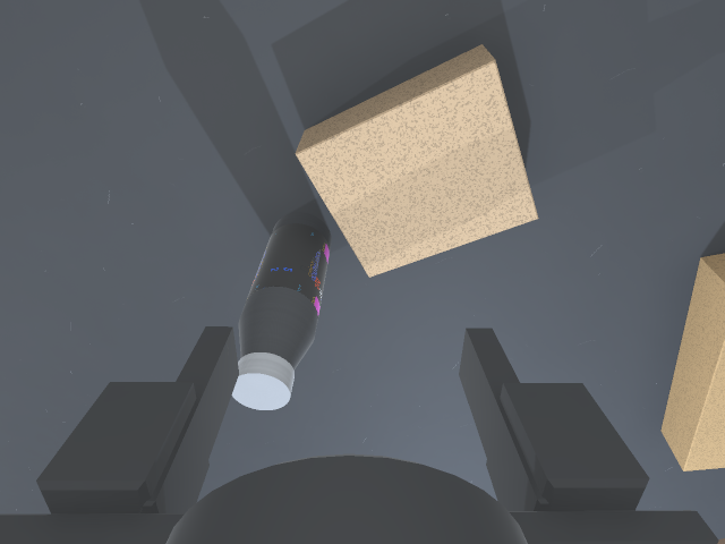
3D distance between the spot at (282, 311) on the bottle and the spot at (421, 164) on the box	11 cm
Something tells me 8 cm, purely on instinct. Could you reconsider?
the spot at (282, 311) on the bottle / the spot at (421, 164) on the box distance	11 cm
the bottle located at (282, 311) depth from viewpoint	23 cm
